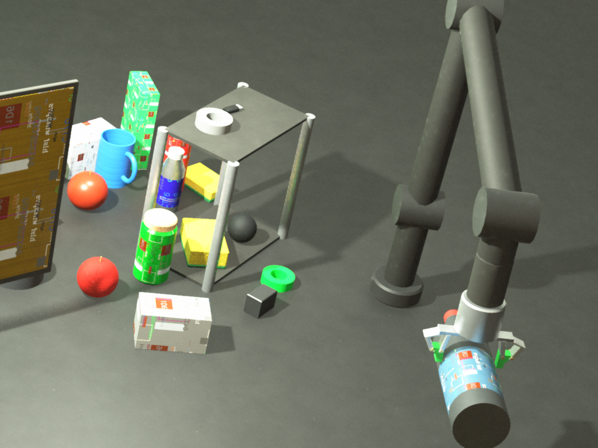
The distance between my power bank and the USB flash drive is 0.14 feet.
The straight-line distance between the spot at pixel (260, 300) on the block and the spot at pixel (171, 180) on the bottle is 1.2 feet.
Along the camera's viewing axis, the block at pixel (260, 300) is 10.3 feet out.
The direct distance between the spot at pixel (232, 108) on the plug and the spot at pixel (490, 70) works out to 1.9 feet.
